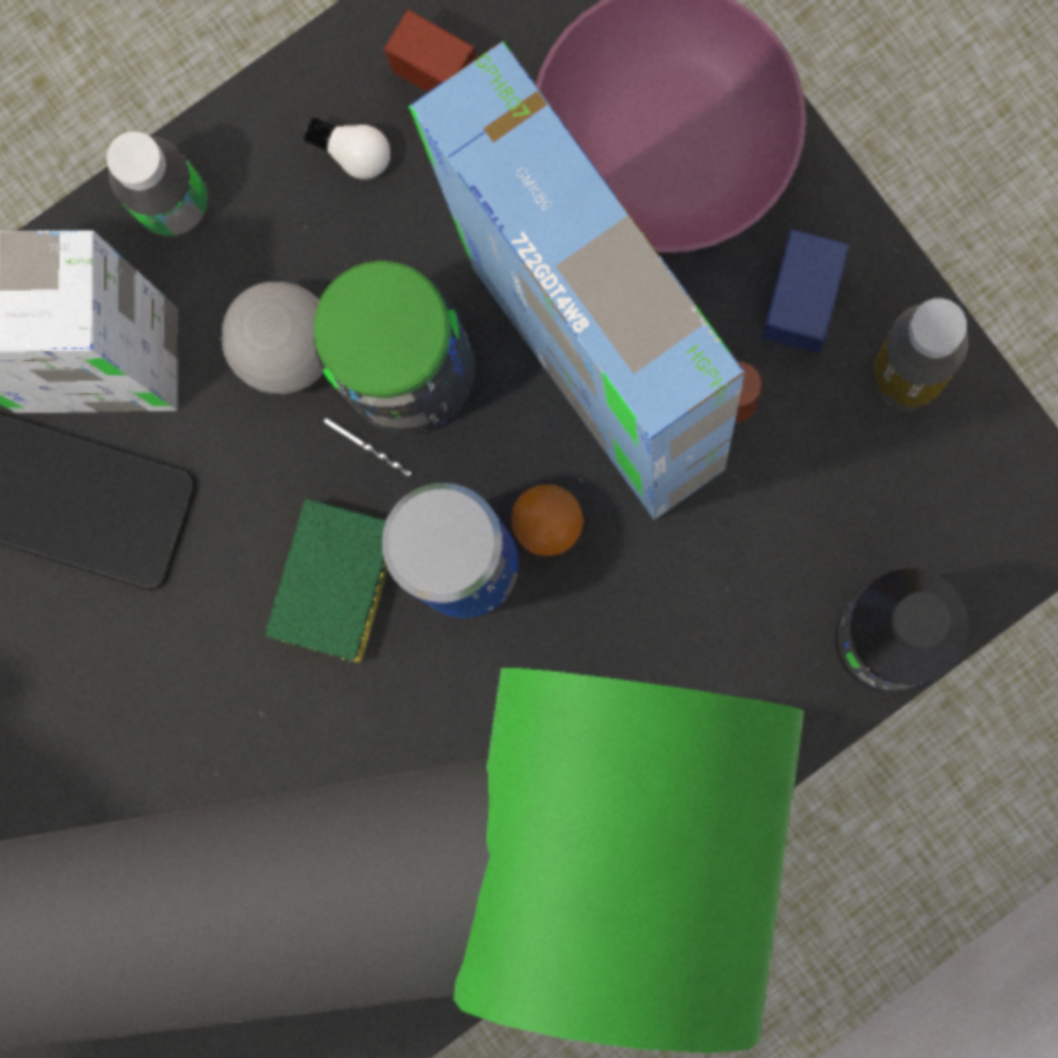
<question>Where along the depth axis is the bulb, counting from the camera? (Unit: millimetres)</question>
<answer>1107 millimeters</answer>
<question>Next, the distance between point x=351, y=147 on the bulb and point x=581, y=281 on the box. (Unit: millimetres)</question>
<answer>332 millimeters</answer>
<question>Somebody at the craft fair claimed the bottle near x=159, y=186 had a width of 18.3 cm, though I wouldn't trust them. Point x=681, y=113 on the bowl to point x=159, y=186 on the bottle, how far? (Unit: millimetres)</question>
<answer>320 millimeters</answer>
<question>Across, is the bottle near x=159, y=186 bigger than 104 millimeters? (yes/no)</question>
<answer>No</answer>
